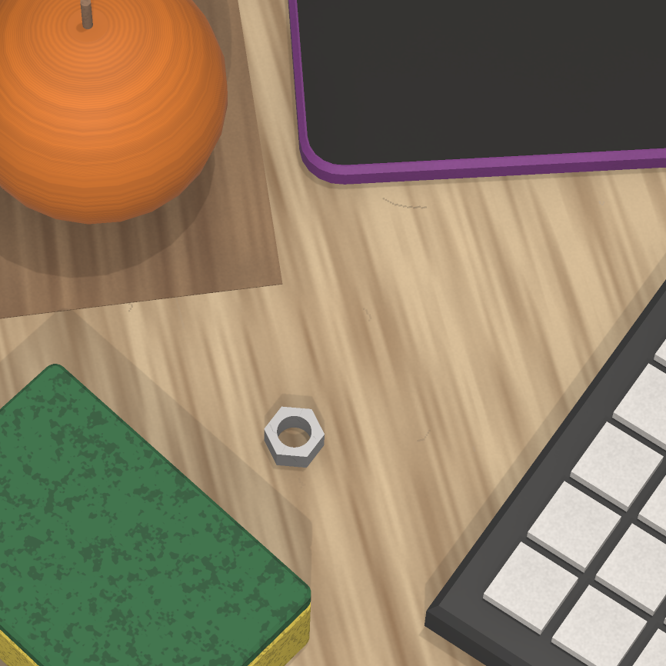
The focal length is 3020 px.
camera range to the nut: 0.739m
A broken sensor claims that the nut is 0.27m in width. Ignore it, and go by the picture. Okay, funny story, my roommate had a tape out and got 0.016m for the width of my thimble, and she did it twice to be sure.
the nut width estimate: 0.015m
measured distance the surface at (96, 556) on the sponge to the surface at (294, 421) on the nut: 0.071m
